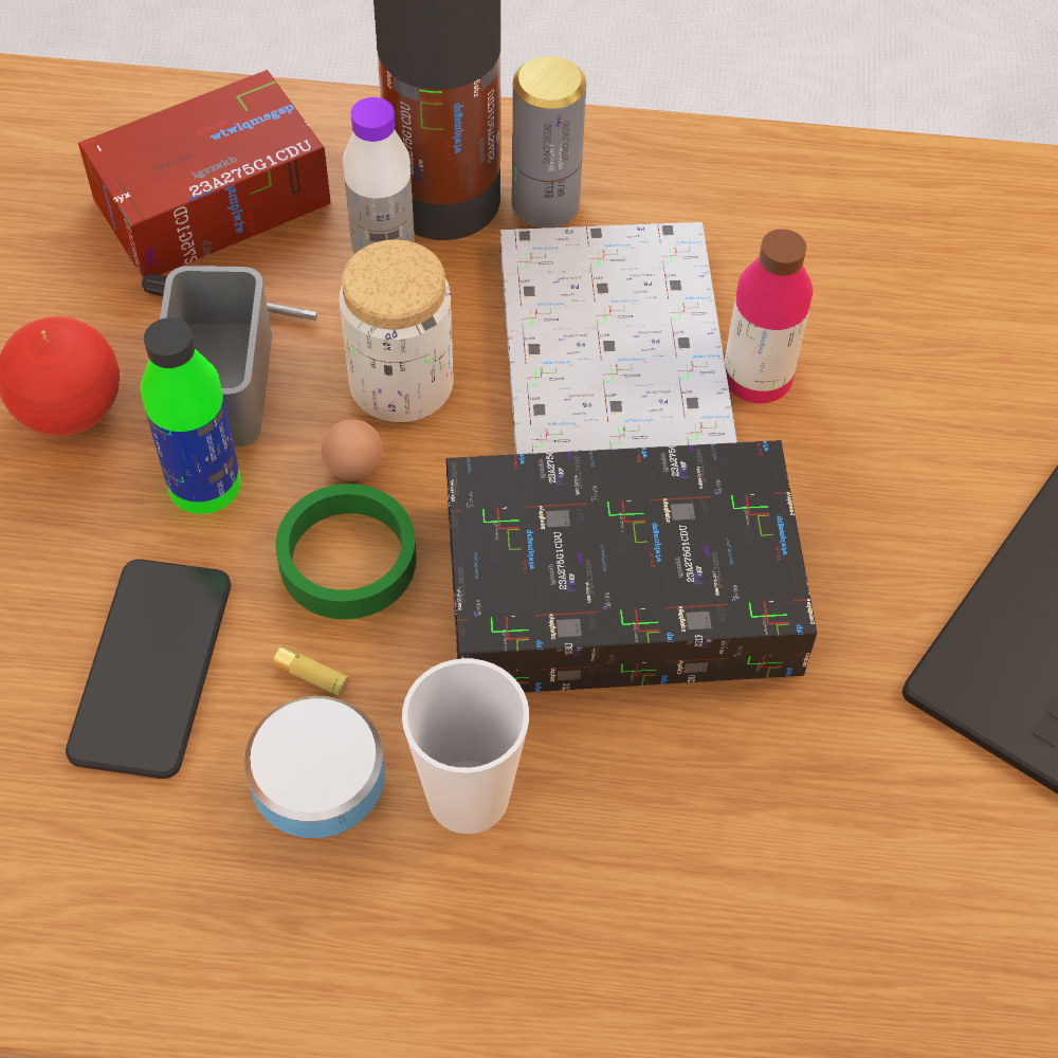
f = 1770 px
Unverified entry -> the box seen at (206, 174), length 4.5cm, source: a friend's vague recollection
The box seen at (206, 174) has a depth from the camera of 131.2cm.
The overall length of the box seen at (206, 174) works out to 17.1cm.
